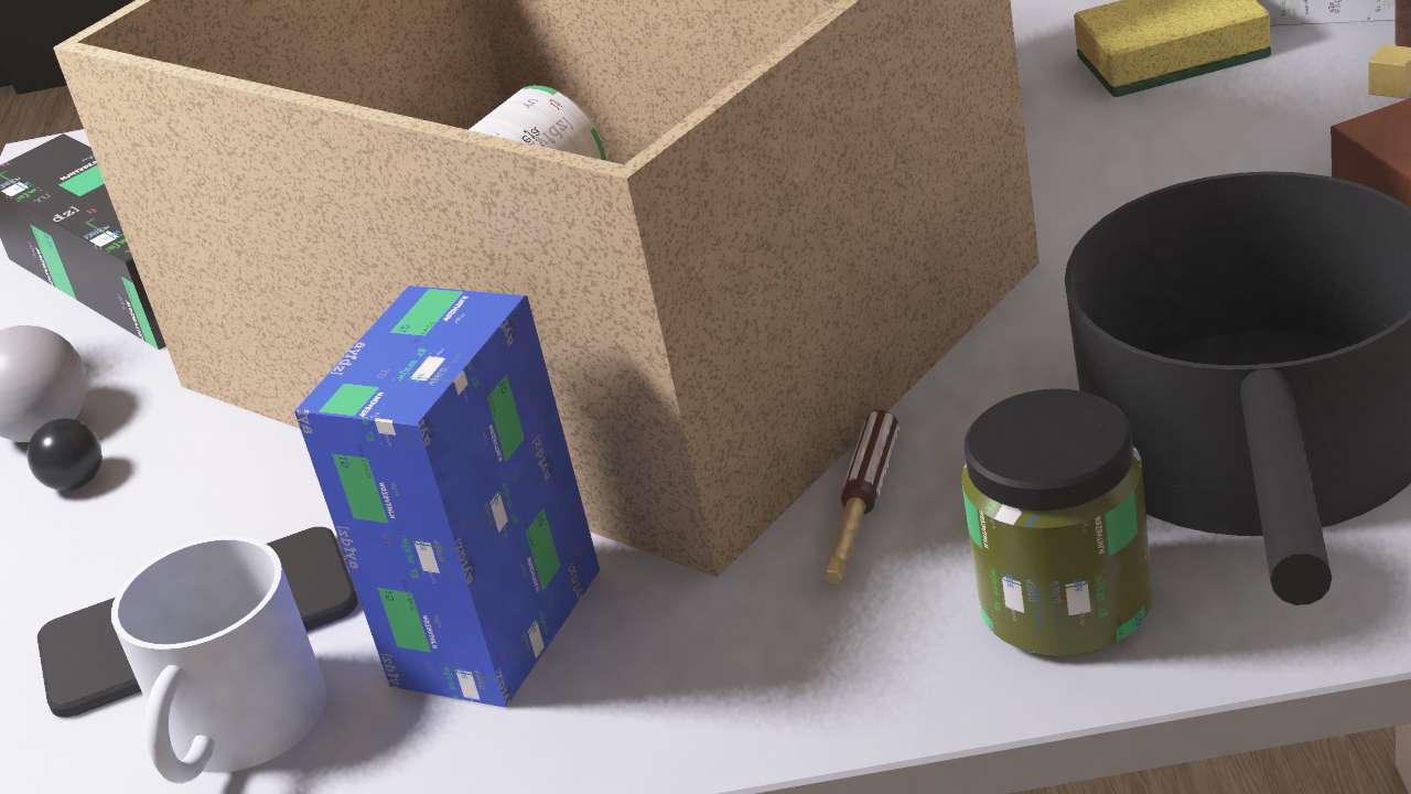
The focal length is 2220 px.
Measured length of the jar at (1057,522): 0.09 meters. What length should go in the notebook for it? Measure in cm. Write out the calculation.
Actual span ≈ 9.0 cm (as stated)
No estimate is needed, so the answer is 9.0 cm.
